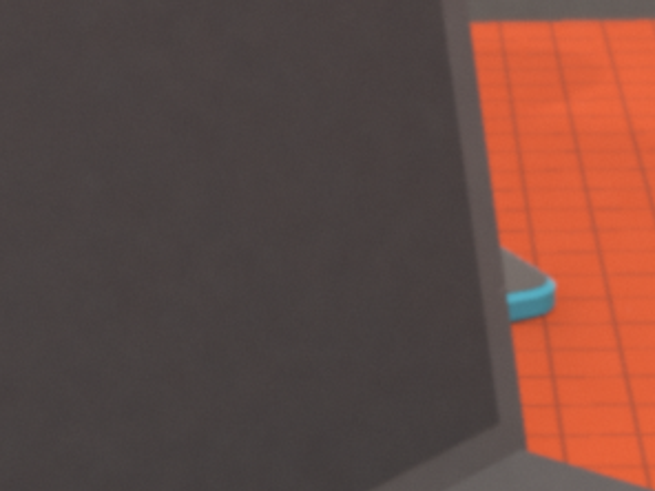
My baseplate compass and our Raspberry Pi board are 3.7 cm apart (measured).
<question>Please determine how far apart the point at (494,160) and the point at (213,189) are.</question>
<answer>about 31.6 cm</answer>
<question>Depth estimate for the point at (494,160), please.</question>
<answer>about 85 cm</answer>
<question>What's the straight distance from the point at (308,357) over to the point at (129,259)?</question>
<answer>about 5.5 cm</answer>
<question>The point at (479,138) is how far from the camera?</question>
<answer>about 60.5 cm</answer>
